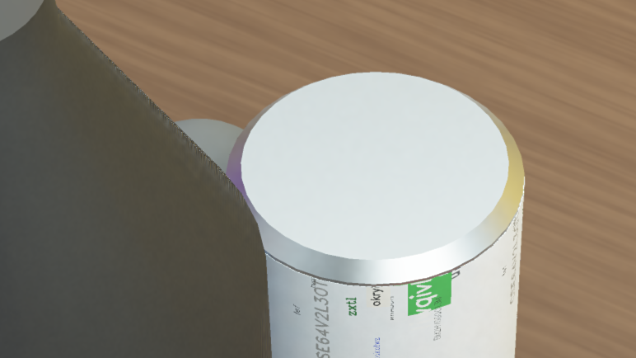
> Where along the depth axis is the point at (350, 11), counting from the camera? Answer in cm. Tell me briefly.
It's roughly 77.9cm from the lens.
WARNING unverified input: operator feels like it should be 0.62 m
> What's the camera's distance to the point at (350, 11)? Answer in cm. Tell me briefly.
The camera is 77.9cm from the point at (350, 11).
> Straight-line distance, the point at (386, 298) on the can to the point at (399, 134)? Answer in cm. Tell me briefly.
Roughly 4.8cm in a straight line.
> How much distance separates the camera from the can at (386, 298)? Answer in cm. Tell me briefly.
Around 55cm.
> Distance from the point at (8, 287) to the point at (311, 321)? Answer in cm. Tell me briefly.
Straight line: 22.9cm.
